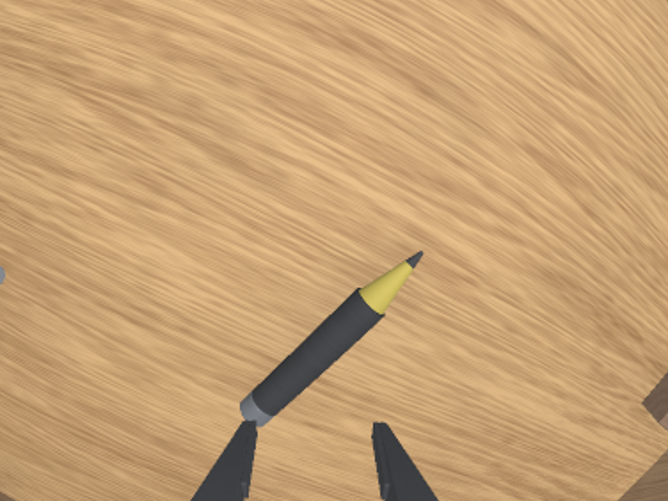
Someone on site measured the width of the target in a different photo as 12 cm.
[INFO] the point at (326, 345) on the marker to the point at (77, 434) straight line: 13.9 cm
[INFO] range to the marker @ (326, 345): 14.3 cm
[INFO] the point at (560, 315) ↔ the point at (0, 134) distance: 23.2 cm
